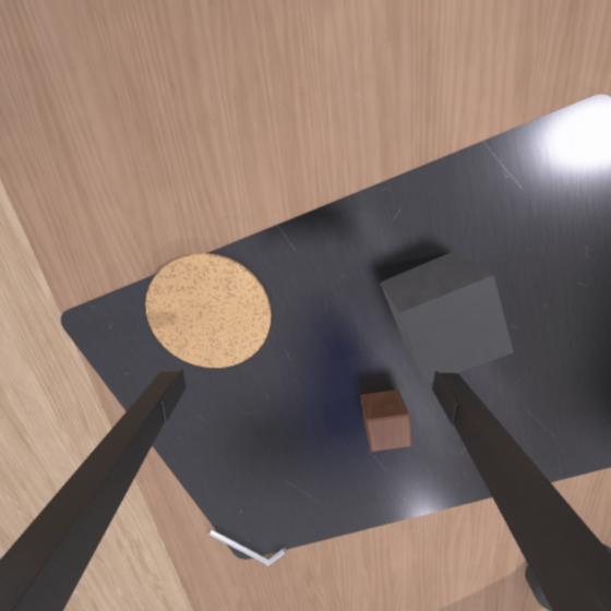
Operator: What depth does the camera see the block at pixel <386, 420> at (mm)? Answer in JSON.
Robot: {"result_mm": 233}
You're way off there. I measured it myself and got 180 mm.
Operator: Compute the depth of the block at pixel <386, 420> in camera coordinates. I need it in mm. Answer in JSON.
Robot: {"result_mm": 180}
